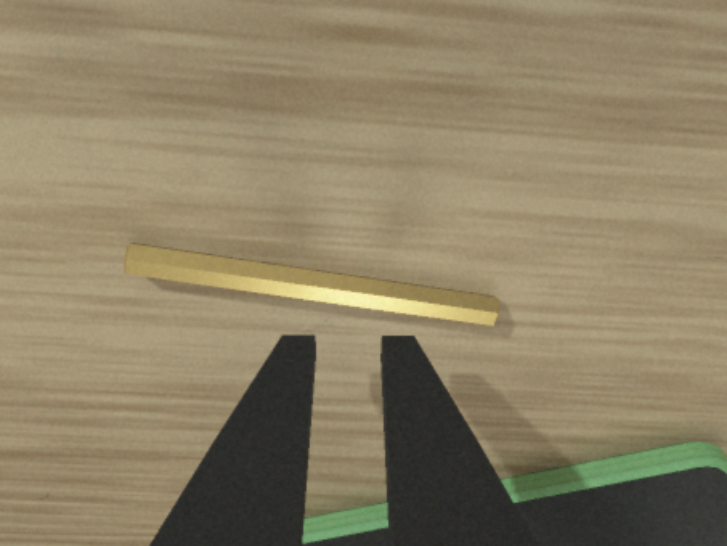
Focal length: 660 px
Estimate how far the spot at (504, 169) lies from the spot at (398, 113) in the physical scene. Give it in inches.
1
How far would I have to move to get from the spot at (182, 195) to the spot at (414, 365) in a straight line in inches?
2.3
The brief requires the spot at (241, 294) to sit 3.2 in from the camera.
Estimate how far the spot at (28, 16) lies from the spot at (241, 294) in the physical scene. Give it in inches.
2.6
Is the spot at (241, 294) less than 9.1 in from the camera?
Yes
